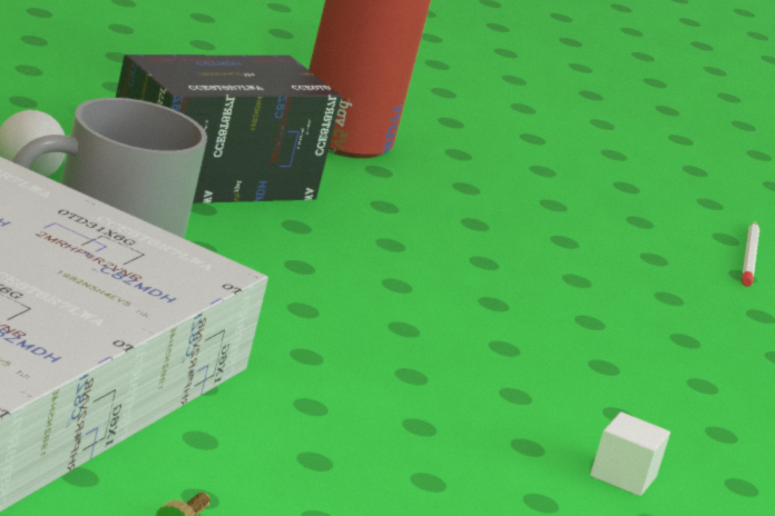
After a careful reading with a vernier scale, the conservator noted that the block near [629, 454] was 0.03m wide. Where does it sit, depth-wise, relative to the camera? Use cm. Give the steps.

Physical size: about 3.0 cm (given)
Opposite edges: (600, 442), (659, 465)
Apparent size = sqrt((659 - 600)^2 + (465 - 442)^2) = 63 px
Focal length: about 2610 px
Distance from the camera = focal length * physical size / apparent size = 2610 * 3.0 / 63 = 124.3 cm
